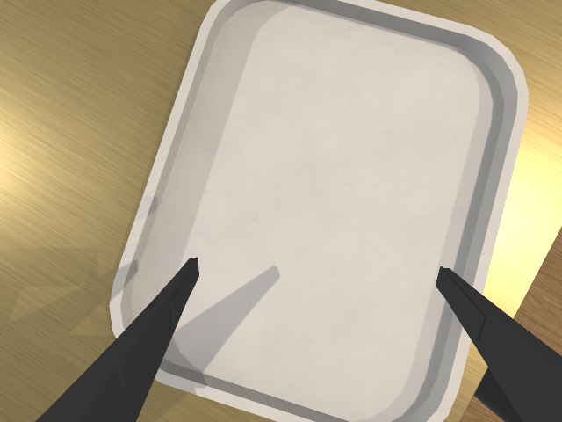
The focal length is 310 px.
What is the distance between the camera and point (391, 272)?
~0.227 metres
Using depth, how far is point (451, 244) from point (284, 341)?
~0.143 metres
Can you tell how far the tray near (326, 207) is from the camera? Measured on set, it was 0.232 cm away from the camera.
Roughly 0.232 metres. The 0.232 cm figure must have the wrong number or unit.
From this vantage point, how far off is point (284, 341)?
~0.225 metres
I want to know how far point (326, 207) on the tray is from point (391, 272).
~0.068 metres
